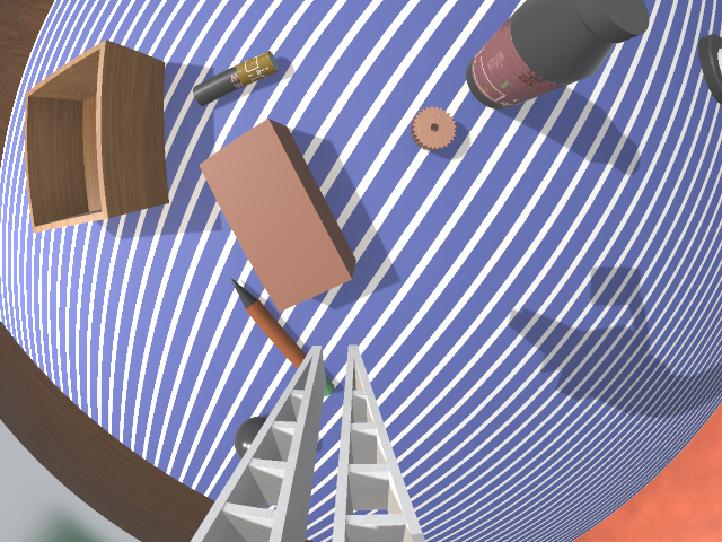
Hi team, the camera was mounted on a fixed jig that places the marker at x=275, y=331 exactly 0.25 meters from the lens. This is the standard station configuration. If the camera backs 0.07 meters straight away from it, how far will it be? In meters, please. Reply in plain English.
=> That would be 0.32 meters.
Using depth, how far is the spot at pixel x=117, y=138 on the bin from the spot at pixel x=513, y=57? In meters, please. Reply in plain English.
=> 0.249 meters
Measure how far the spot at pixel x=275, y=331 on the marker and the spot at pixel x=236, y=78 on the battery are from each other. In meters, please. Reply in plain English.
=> I get 0.199 meters.
